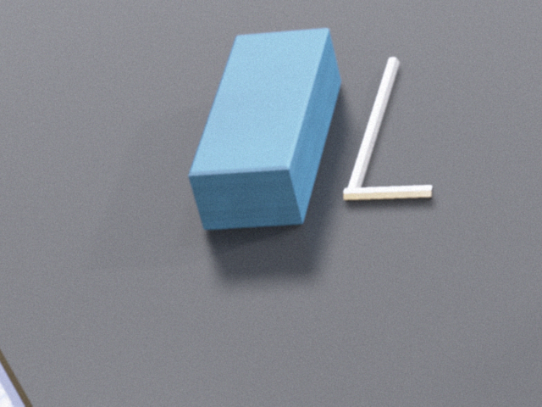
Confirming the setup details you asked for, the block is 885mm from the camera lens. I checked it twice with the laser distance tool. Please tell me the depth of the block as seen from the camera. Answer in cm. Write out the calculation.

Distance from the camera = 88.5 cm (your figure)
There's nothing to calculate: the depth is 88.5 cm.
